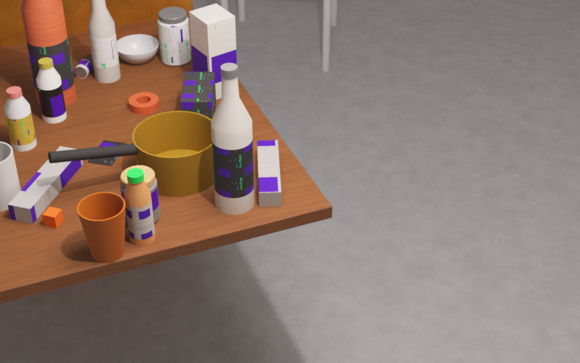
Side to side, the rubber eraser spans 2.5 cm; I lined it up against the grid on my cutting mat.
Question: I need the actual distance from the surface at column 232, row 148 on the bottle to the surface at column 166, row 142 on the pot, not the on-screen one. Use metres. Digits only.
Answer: 0.29

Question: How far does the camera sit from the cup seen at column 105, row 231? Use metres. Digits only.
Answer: 1.68

